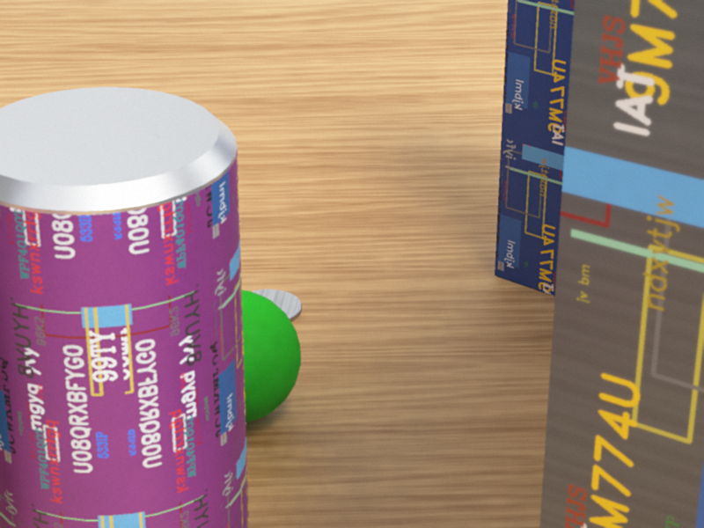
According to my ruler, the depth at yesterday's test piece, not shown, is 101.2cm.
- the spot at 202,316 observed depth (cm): 39.7
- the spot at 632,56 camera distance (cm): 28.1
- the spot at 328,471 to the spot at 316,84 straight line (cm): 29.8
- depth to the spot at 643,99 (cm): 28.3
